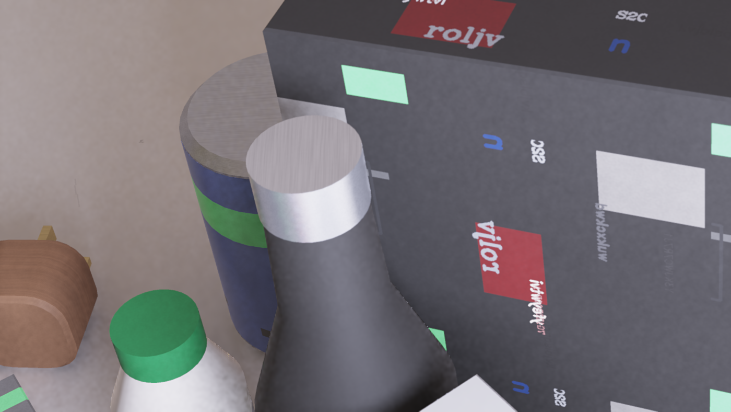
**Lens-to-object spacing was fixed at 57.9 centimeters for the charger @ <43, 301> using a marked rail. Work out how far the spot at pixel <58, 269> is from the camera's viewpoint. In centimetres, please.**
59 centimetres.

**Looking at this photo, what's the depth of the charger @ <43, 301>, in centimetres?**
57.9 centimetres.

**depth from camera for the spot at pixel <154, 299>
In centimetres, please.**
47.6 centimetres.

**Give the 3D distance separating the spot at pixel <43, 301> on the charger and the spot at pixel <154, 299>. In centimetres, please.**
11.6 centimetres.

